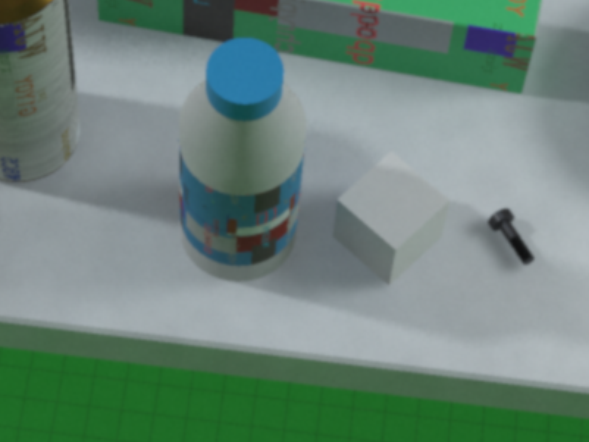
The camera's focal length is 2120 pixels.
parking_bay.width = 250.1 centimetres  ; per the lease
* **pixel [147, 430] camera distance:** 172.3 centimetres
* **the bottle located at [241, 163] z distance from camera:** 82.9 centimetres
